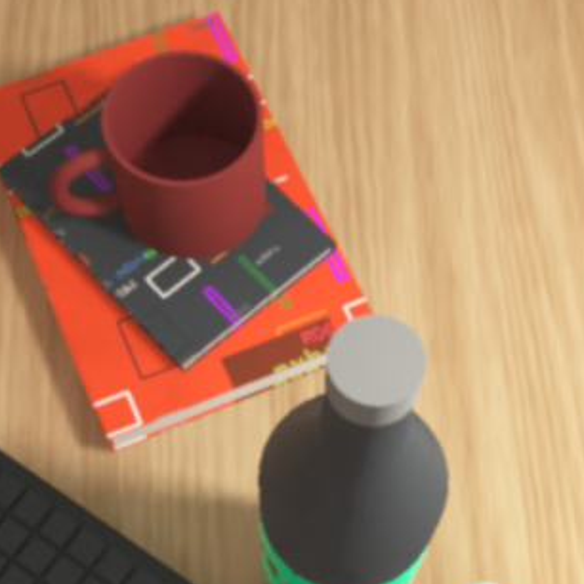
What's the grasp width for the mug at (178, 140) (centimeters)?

9.5 cm

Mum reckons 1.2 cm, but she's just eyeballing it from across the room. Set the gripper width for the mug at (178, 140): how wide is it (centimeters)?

9.5 cm

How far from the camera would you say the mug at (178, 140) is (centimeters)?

66.9 cm

